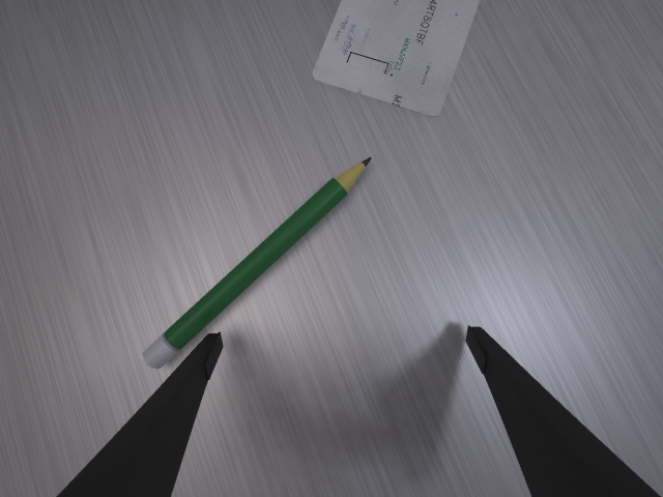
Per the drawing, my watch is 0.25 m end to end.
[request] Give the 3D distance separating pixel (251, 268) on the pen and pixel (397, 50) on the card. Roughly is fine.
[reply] approx 0.11 m
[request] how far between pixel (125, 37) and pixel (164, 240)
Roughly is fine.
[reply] They're about 0.09 m apart.
